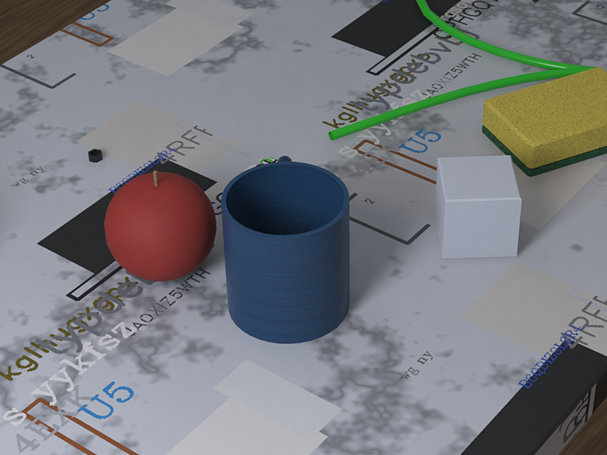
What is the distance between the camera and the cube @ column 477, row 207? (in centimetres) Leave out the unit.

92.9

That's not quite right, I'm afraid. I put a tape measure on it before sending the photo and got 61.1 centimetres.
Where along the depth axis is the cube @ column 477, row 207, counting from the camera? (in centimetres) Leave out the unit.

61.1

